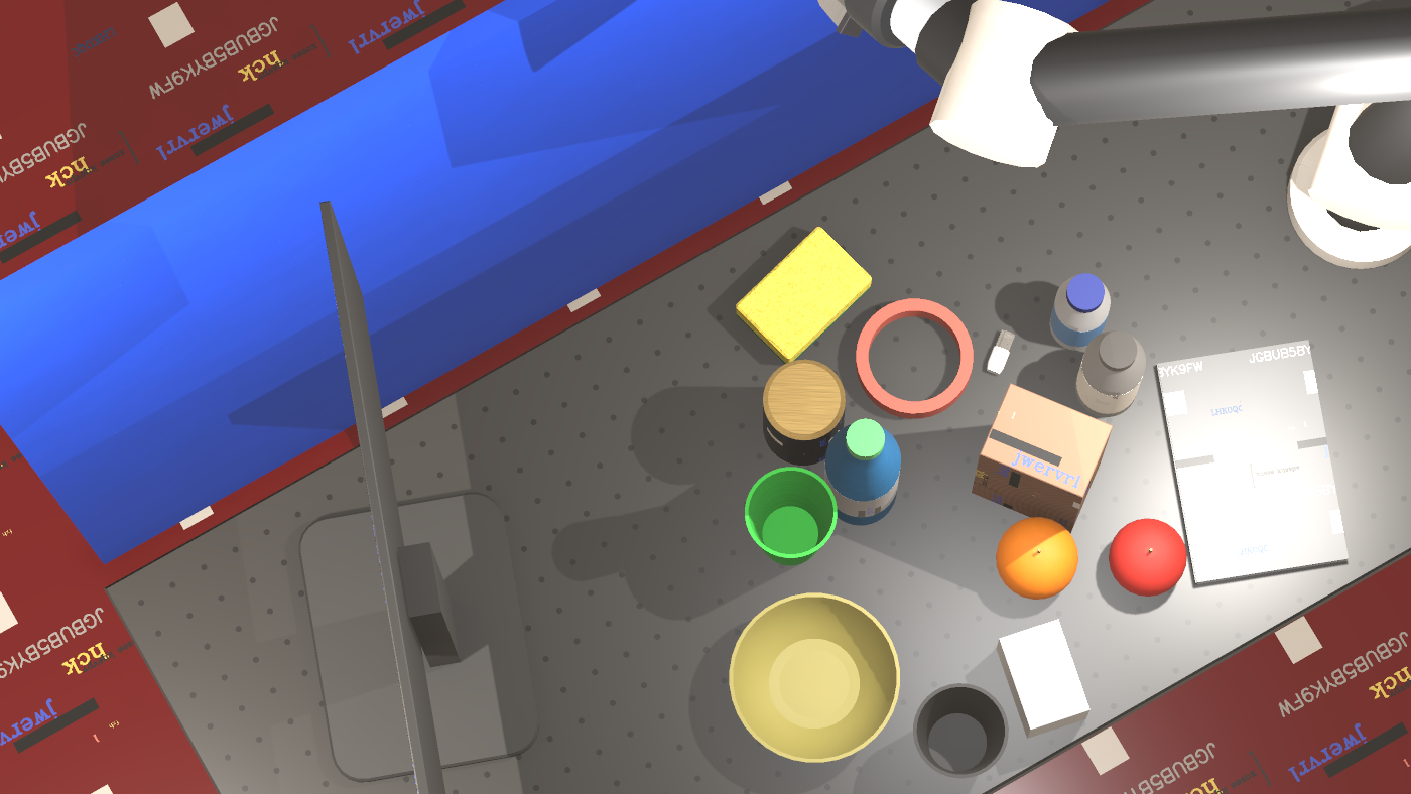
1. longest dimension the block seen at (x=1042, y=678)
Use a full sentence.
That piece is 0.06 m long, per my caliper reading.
Along its longest axis, the block seen at (x=1042, y=678) measures 0.06 m.
